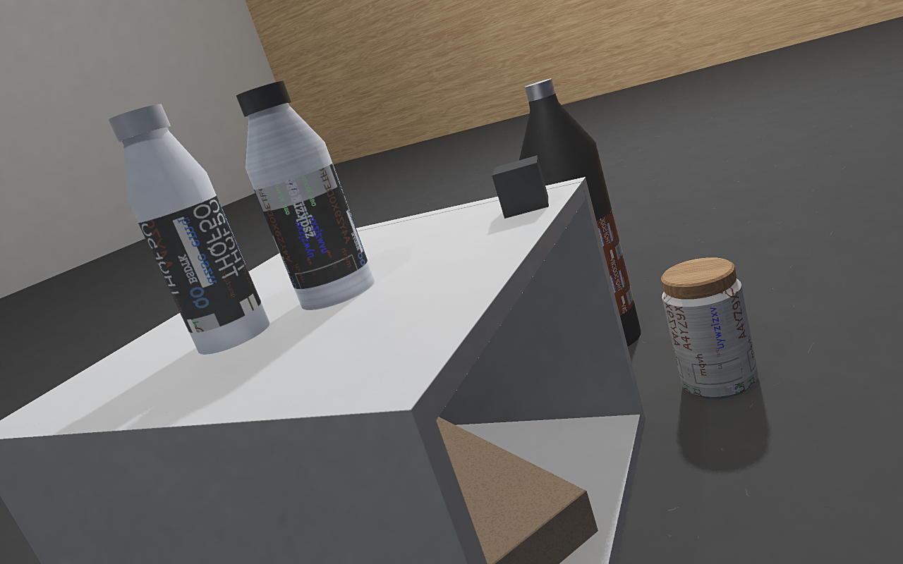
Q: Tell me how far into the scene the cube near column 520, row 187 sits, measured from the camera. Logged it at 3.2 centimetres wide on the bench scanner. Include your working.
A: Real span ≈ 3.2 cm, as given
Edge pixels: (497, 193), (544, 180)
Apparent span = √((544 - 497)² + (193 - 180)²) = 49 px
Focal length ≈ 660 px
Distance = focal length · real span / apparent span = 660 · 3.2 / 49 = 43.1 cm
